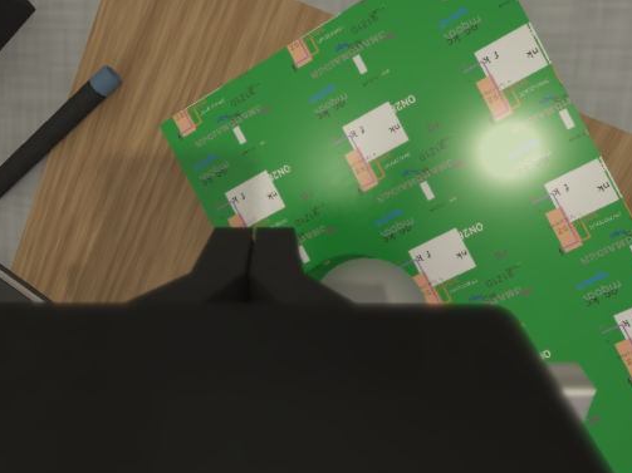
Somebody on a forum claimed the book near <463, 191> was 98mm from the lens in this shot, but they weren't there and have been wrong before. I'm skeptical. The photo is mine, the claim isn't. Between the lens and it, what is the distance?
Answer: Roughly 185mm.
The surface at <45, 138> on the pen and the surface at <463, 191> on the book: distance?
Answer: Roughly 178mm.
